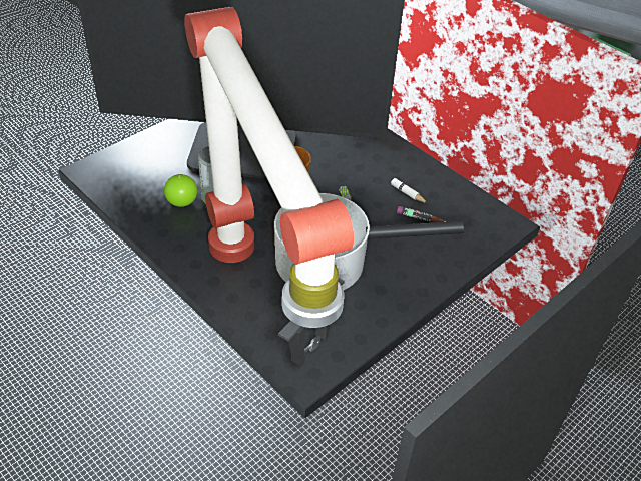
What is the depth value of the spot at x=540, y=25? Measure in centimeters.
167 cm
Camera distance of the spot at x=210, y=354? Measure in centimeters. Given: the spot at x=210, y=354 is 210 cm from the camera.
210 cm
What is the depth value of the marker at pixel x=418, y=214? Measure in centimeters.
151 cm
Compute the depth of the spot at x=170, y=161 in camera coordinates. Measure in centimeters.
161 cm
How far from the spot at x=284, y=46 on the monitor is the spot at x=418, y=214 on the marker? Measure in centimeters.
42 cm
